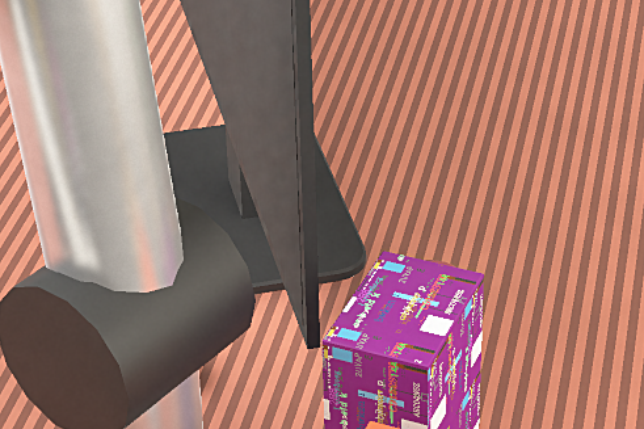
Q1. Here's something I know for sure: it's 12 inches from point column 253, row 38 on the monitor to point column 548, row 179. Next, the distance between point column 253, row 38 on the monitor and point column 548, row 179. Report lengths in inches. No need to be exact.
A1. 12 inches.

